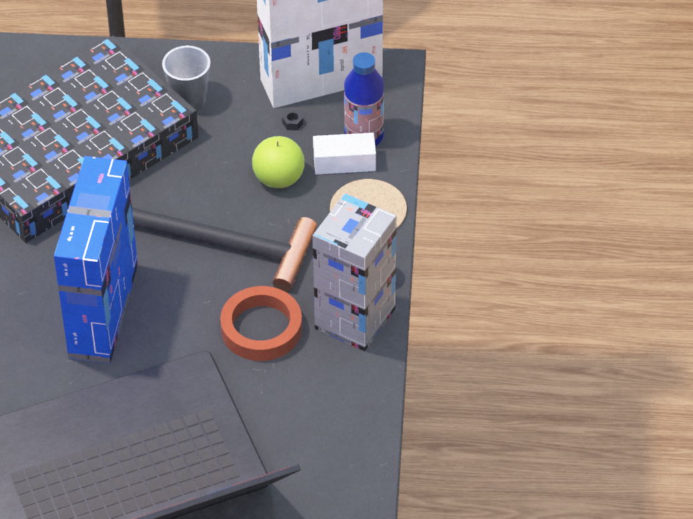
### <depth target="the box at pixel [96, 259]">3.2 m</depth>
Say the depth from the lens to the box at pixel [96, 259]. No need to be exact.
3.2 m

